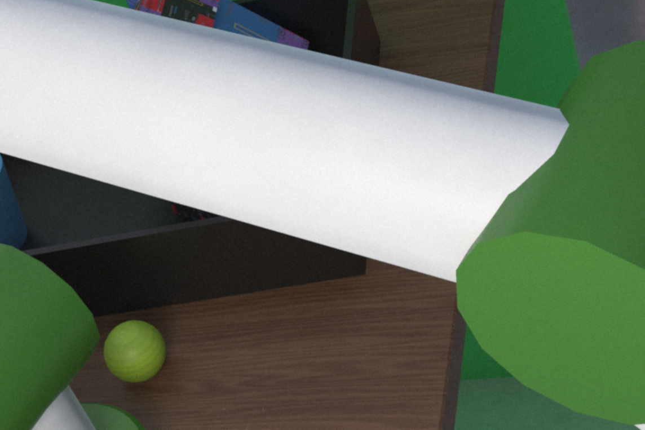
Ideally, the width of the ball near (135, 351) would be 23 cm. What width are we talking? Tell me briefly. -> I'd put it at 4.5 cm.
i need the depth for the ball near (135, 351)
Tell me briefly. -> Approximately 100.8 cm.
